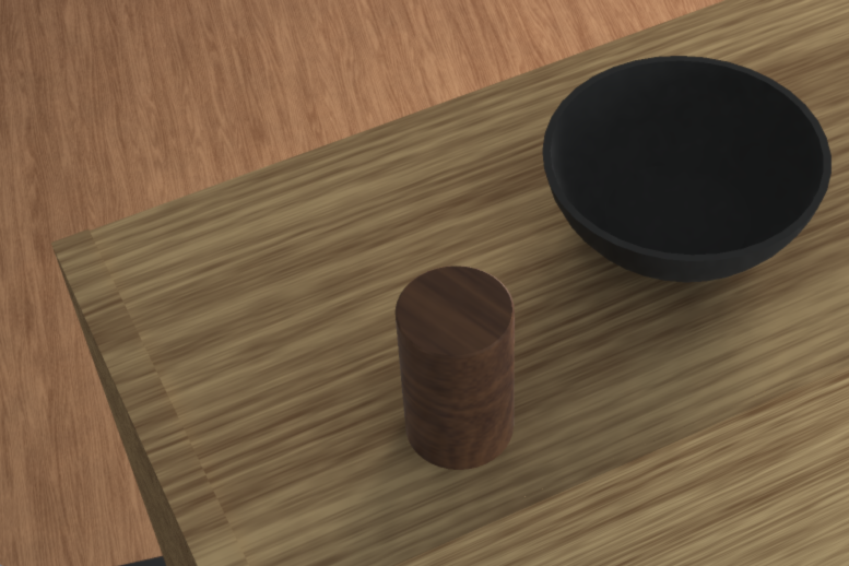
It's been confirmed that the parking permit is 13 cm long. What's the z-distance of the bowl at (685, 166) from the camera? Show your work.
True size ≈ 10.5 cm
Opposite edges: (544, 168), (830, 168)
Size in pixels = 830 - 544 = 286 px
Focal length ≈ 1540 px
Depth = focal length * true size / size in pixels = 1540 * 10.5 / 286 = 56.5 cm
